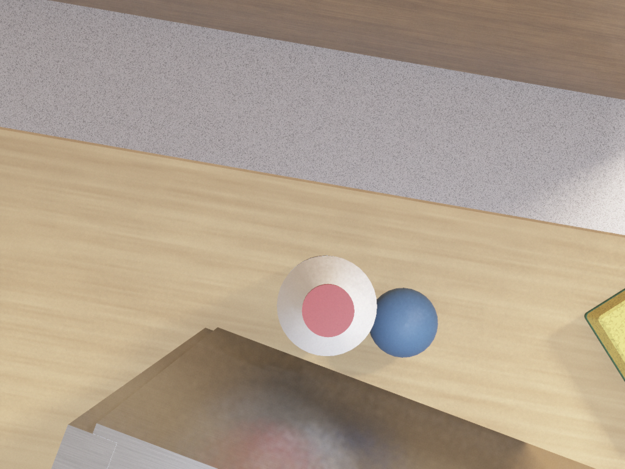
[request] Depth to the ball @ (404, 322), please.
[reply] 65.3 cm
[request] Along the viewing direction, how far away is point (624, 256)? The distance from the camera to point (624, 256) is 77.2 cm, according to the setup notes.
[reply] 77.2 cm
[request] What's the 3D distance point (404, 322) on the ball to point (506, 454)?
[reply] 12.3 cm
